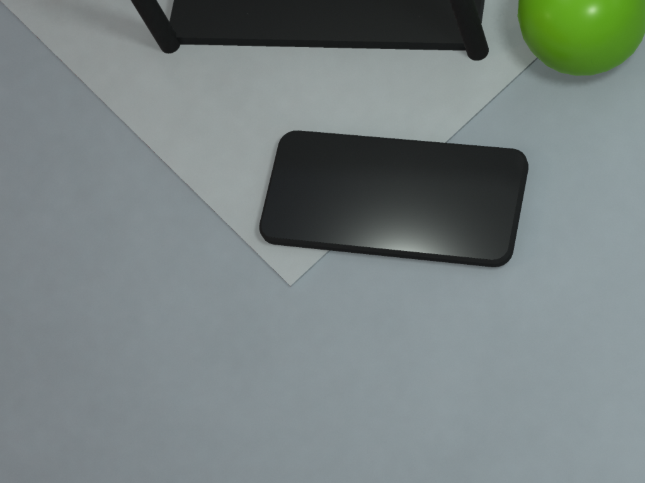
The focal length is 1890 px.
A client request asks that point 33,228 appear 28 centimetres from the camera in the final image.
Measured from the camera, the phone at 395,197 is 113.3 centimetres away.
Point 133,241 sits 117.4 centimetres from the camera.
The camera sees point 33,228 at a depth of 119.5 centimetres.
